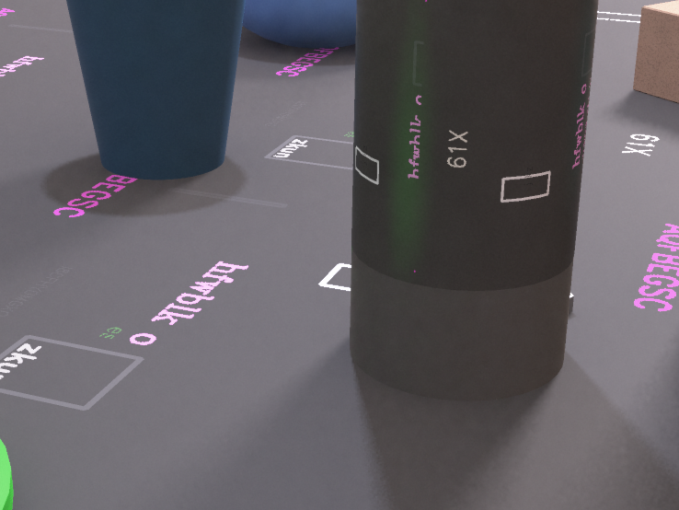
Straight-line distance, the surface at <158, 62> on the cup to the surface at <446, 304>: 236 millimeters.
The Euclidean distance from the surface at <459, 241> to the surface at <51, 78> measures 449 millimeters.
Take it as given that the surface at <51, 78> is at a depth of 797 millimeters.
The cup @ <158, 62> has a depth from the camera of 601 millimeters.
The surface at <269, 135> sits 698 millimeters from the camera.
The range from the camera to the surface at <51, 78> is 797 millimeters.
